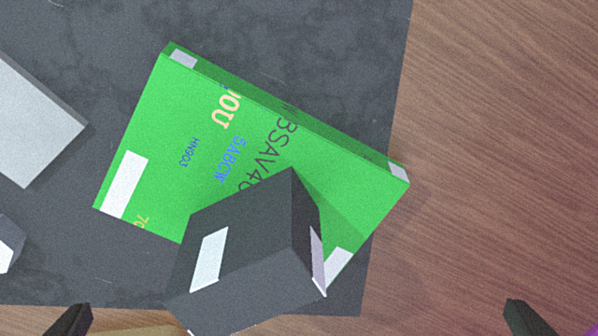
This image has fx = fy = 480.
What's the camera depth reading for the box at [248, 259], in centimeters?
about 24 centimeters
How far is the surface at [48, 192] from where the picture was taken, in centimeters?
about 33.9 centimeters
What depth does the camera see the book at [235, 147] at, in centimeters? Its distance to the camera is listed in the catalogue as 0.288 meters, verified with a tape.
28.8 centimeters
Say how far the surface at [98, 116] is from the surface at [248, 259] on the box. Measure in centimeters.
about 14.6 centimeters
